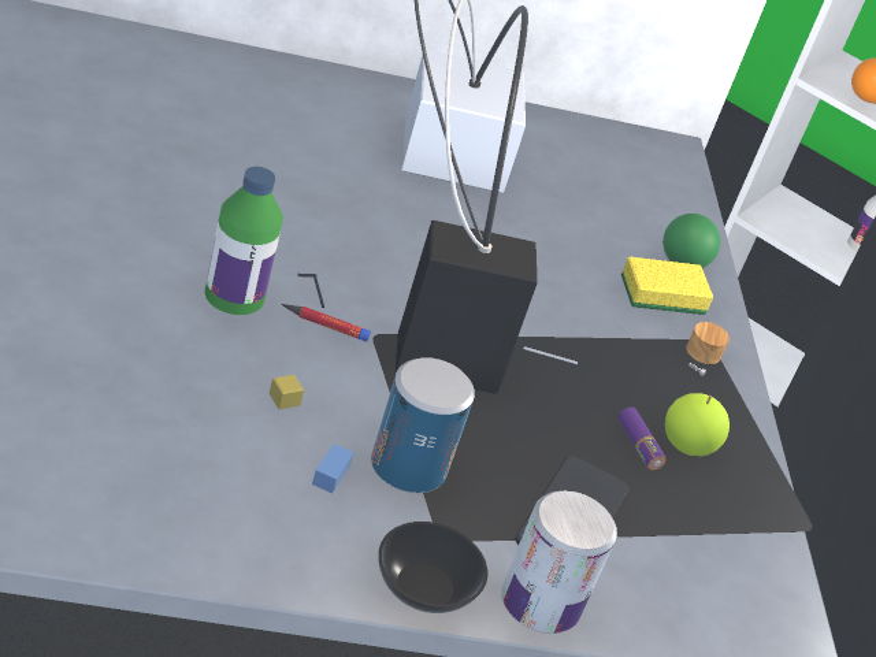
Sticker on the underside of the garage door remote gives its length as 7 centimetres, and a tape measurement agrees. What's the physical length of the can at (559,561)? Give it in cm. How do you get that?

Distance from the camera ≈ 139.1 cm
Endpoints: (531, 629), (585, 496)
Size in the image = √((585 - 531)² + (629 - 496)²) = 144 px
Focal length ≈ 1610 px
Physical size = distance from the camera × size in the image / focal length = 139.1 × 144 / 1610 = 12.4 cm
